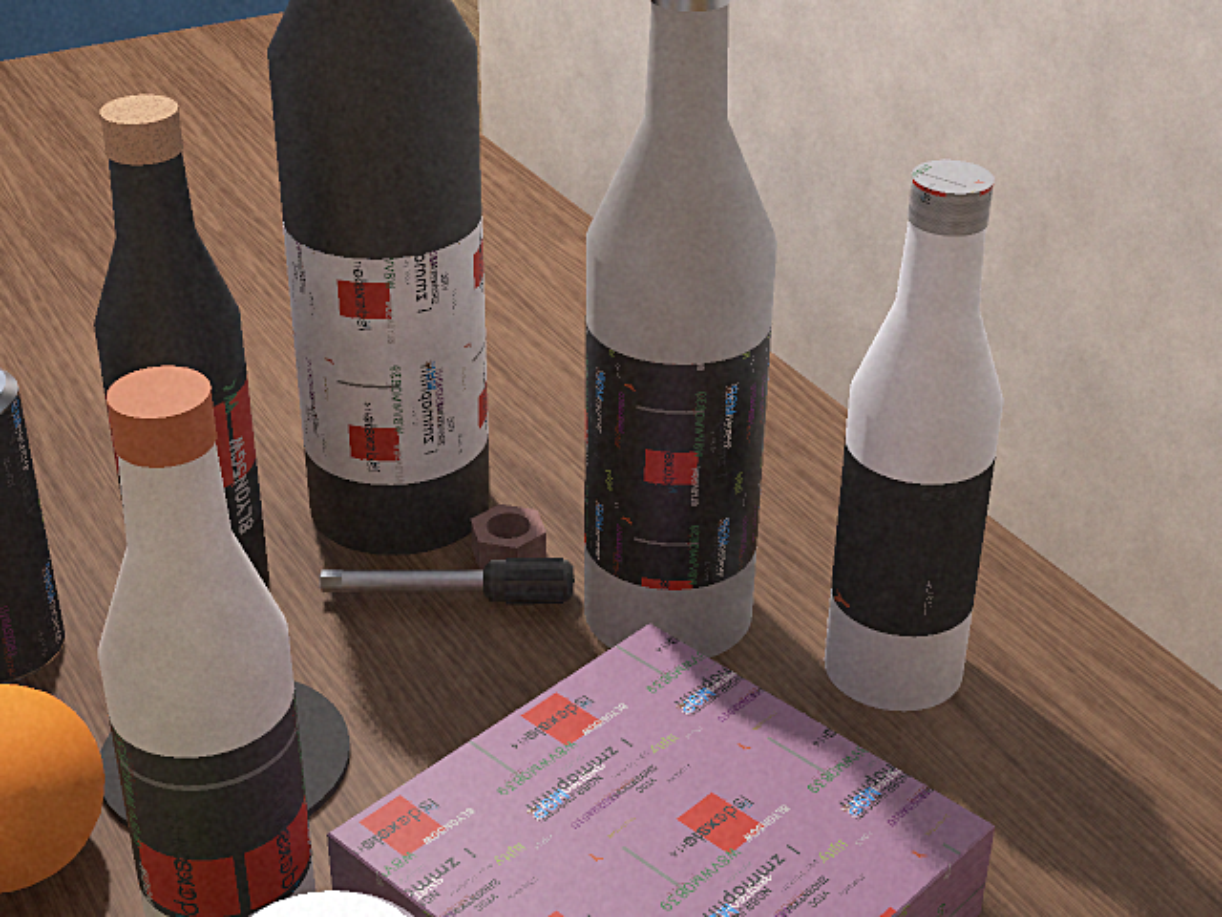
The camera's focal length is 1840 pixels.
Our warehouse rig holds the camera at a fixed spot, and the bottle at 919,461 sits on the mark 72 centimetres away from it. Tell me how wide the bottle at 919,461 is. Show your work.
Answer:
Distance from the camera = 72.0 cm, as given
Edges: (847, 425), (995, 444)
Size in the image = sqrt((995 - 847)**2 + (444 - 425)**2) = 149 px
Real size = distance from the camera * size in the image / focal length = 72.0 * 149 / 1840 = 5.8 cm
